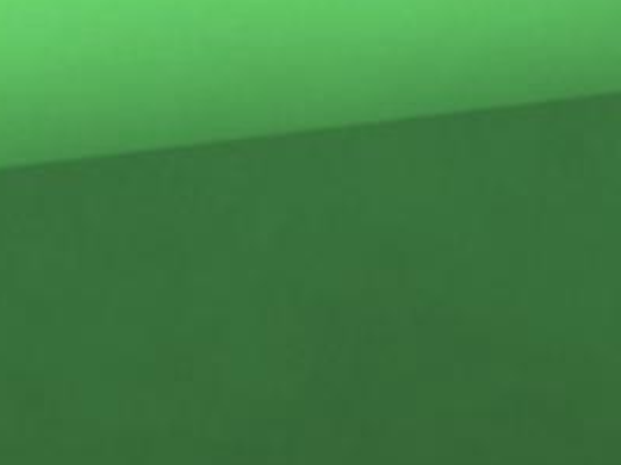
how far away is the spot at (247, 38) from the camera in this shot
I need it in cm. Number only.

37.5

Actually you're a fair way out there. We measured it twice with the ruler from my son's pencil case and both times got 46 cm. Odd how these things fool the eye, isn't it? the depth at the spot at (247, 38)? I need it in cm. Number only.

46

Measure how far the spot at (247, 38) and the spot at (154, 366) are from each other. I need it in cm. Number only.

3.8

